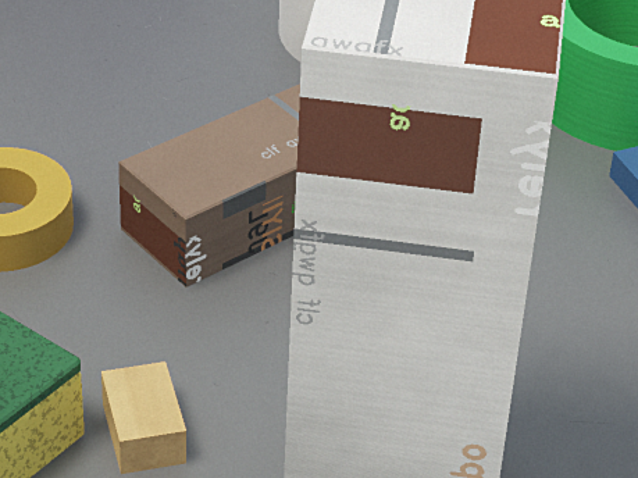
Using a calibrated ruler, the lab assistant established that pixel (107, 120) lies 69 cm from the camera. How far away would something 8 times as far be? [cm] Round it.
That would be 552 cm.
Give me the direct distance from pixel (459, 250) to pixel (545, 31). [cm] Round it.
It comes to 6 cm.
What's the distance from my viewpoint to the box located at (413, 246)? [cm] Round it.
That's 45 cm.
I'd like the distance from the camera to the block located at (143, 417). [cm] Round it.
55 cm.
